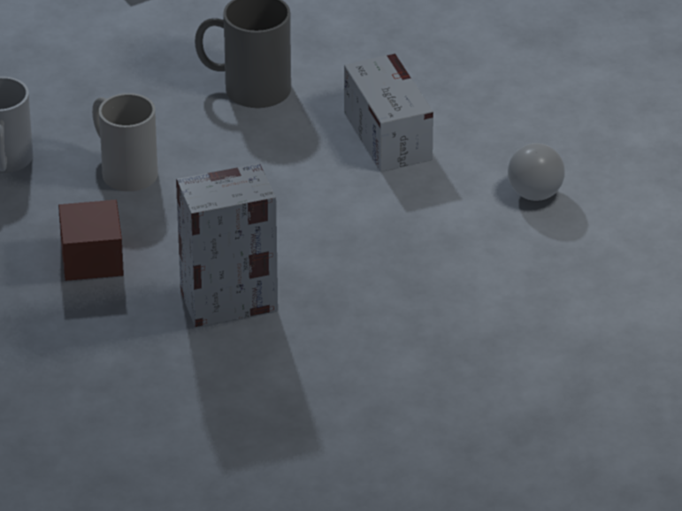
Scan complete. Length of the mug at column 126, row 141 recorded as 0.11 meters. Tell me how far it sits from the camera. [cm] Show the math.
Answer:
Real span = 11.0 cm (as stated)
Edge pixels: (120, 93), (136, 190)
Apparent span = √((136 − 120)² + (190 − 93)²) = 98 px
Focal length ≈ 3450 px
Distance = focal length × real span ÷ apparent span = 3450 × 11.0 ÷ 98 = 387.2 cm
